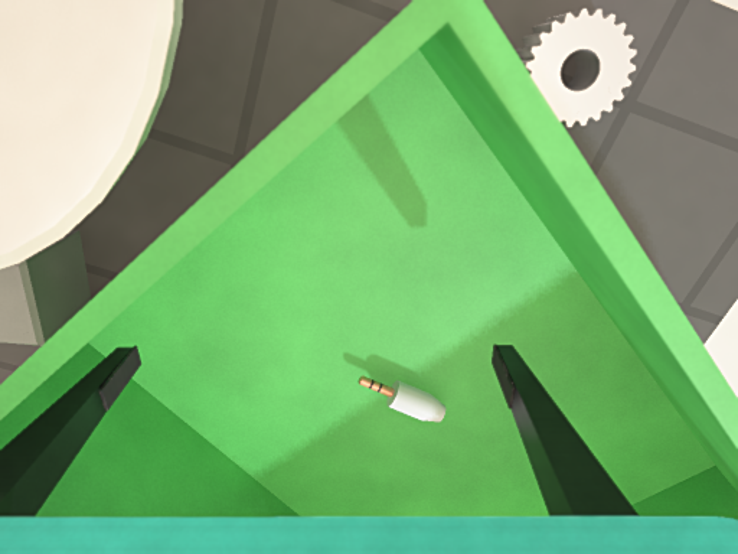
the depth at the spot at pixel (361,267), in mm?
Roughly 165mm.
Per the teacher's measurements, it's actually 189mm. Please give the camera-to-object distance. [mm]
It's 189mm away.
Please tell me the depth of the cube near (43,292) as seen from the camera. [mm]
That's 170mm.
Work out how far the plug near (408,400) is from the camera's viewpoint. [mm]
It's 201mm away.
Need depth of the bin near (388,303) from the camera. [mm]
The depth is 195mm.
